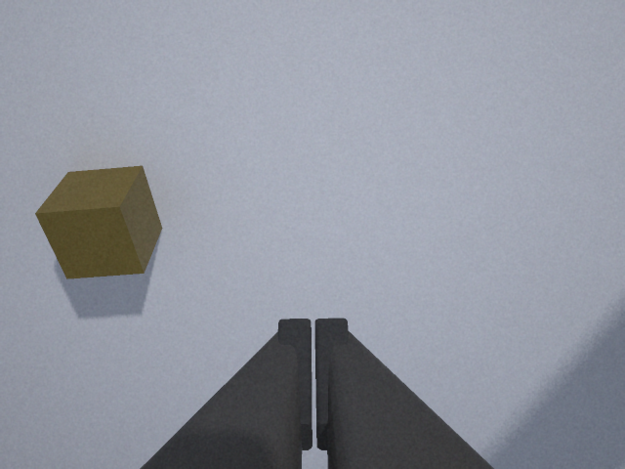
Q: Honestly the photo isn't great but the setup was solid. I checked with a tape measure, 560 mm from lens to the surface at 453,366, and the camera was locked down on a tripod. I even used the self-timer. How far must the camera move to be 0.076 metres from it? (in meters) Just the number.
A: 0.484
